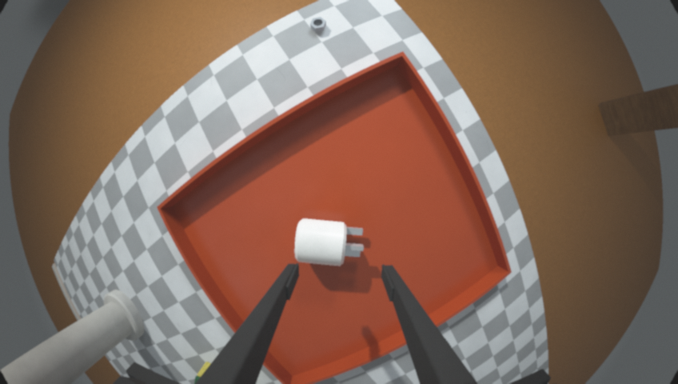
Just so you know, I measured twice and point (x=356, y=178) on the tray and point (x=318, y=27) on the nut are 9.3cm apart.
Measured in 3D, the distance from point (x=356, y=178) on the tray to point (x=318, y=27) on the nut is 9.3cm.
